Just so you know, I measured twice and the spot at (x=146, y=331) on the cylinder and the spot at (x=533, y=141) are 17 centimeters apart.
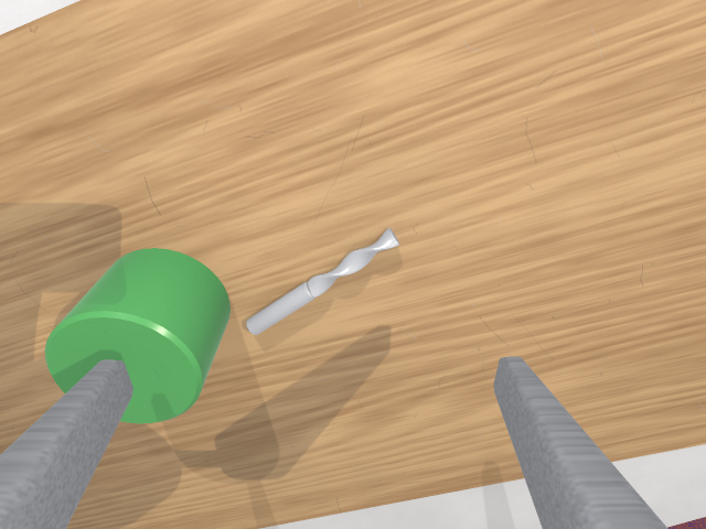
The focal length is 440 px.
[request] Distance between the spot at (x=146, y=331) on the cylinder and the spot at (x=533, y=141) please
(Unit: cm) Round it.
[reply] 17 centimeters.
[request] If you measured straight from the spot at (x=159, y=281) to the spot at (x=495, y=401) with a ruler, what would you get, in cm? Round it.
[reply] About 20 centimeters.
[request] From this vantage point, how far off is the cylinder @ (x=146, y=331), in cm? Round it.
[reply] About 17 centimeters.
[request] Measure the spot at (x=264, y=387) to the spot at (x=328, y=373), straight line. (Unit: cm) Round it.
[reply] About 4 centimeters.
